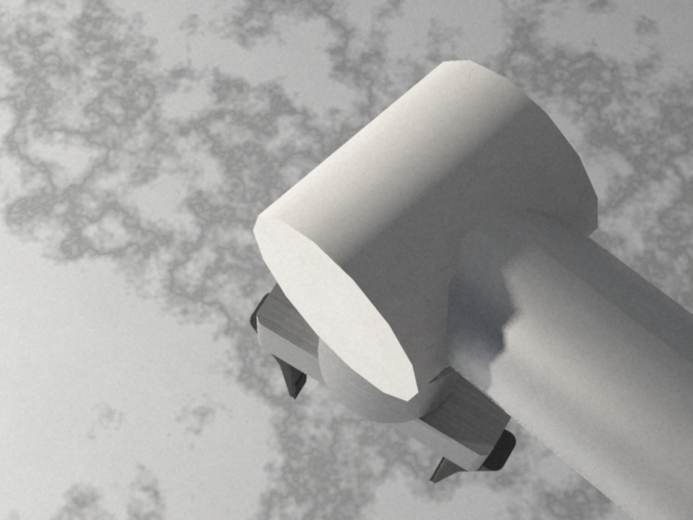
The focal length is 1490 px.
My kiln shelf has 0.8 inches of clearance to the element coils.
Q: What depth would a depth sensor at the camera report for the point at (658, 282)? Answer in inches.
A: approx. 34.8 inches
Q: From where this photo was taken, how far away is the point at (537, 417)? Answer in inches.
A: approx. 13.3 inches
